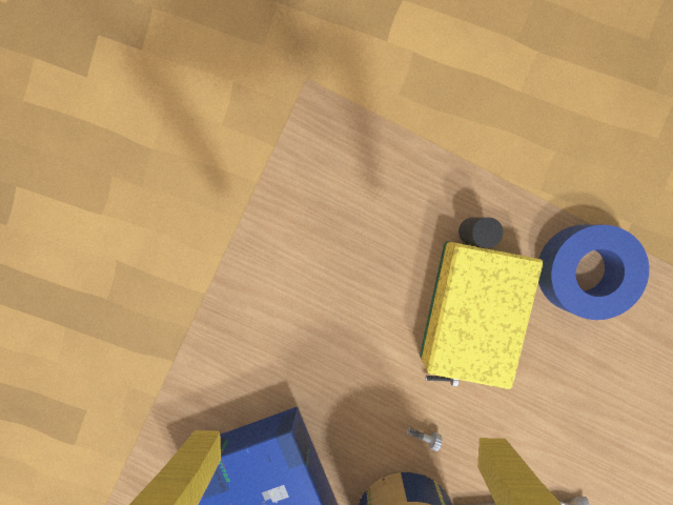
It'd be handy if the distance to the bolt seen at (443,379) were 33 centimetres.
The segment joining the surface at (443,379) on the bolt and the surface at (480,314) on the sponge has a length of 6 centimetres.
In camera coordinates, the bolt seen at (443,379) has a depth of 27 centimetres.
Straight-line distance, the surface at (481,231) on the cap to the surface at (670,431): 22 centimetres.
